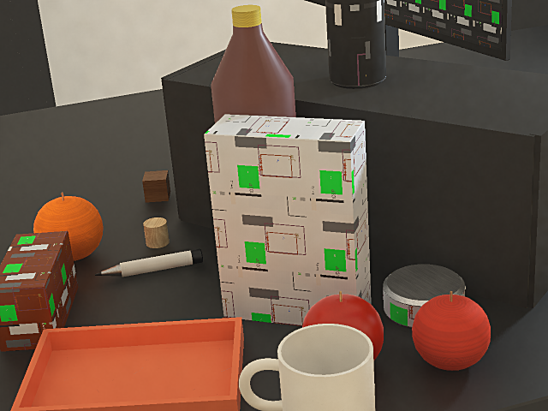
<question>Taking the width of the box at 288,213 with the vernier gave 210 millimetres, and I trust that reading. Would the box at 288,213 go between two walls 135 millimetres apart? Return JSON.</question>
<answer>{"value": false}</answer>
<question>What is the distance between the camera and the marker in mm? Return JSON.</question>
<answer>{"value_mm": 1524}</answer>
